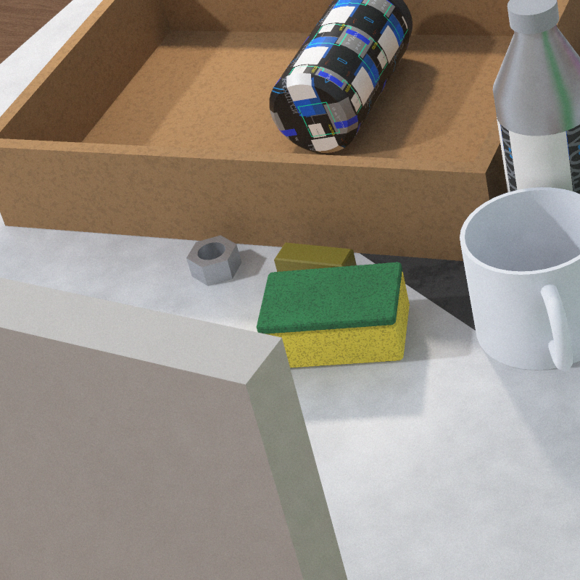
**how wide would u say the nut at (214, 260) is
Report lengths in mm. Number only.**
36

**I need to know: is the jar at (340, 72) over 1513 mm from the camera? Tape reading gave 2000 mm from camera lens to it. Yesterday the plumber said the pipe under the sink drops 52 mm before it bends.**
Yes

